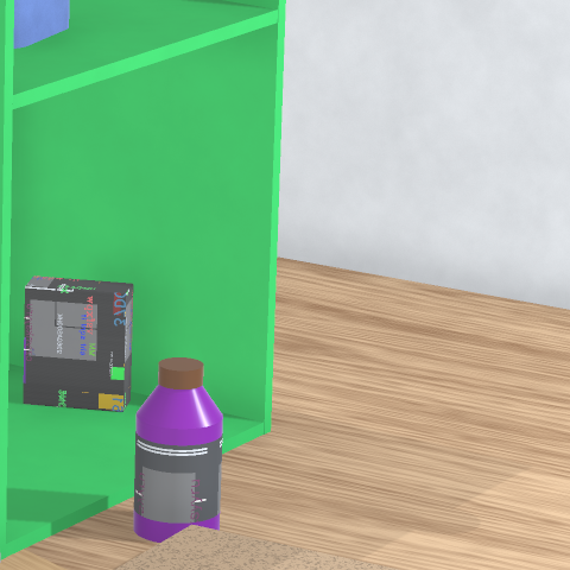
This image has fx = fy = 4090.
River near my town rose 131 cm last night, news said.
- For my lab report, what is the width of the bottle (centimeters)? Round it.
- 6 cm.
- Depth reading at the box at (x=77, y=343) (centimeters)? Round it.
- 294 cm.
